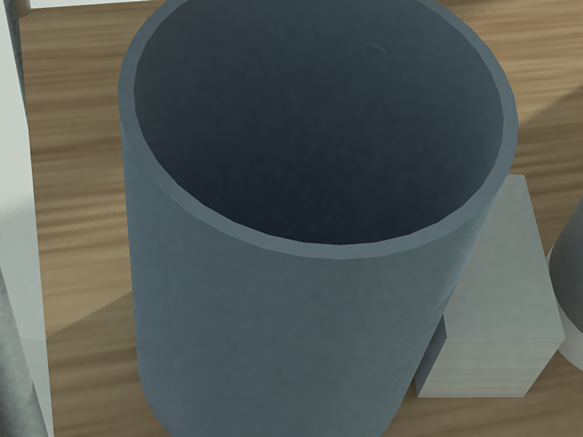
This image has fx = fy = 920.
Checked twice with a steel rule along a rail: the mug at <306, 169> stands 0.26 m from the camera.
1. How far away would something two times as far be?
0.52 m
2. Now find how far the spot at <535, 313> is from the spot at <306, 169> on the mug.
0.074 m
